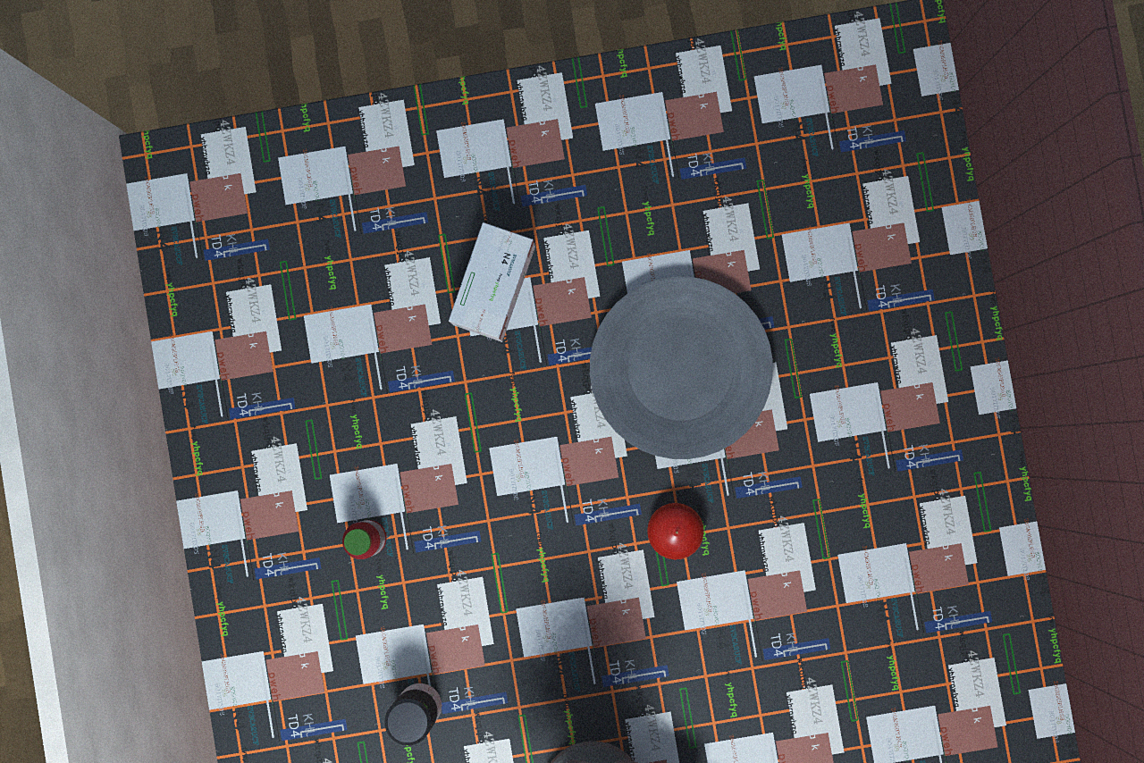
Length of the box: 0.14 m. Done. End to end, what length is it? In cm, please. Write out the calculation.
Real size = 14.0 cm (given)
There's nothing to calculate: the length is 14.0 cm.
